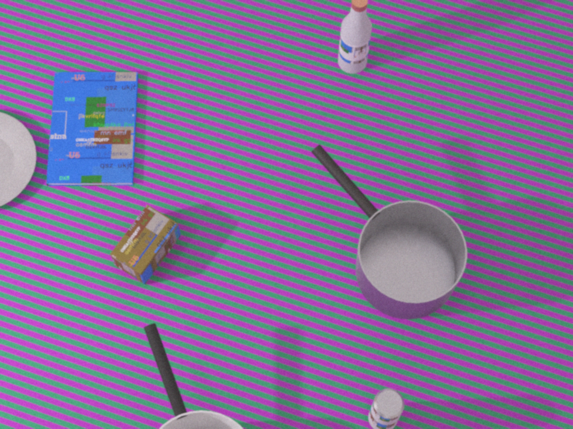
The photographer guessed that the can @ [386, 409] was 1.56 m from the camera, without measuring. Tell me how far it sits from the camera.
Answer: The can @ [386, 409] sits about 1.95 m away.
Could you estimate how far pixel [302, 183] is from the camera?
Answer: 2.25 m, roughly.
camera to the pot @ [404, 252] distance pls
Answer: It's roughly 2.19 m from the lens.
